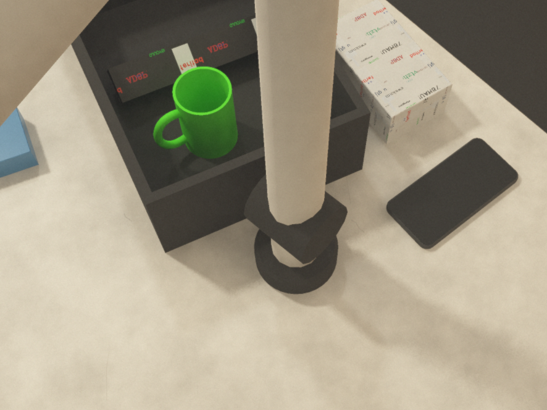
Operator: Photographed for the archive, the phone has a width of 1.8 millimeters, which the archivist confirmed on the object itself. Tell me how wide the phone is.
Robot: 1.8 millimeters can't be right. It looks like about 77 millimeters.
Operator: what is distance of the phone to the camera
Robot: 896 millimeters, roughly.
